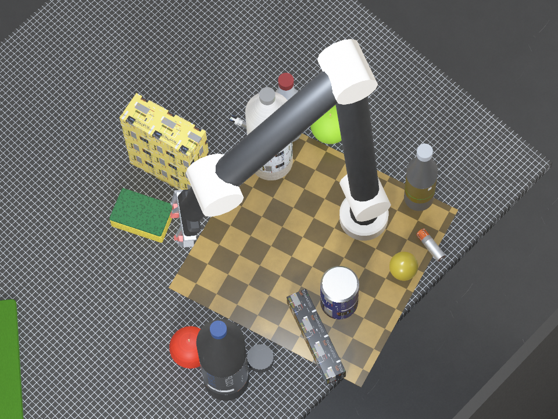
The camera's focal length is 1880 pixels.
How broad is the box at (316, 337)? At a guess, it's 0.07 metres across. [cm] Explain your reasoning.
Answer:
Depth ~ 361.7 cm
Endpoints: (306, 341), (326, 331)
Span in the image = sqrt((326 - 306)**2 + (341 - 331)**2) = 22 px
Real span = depth * span in the image / focal length = 361.7 * 22 / 1880 = 4.2 cm
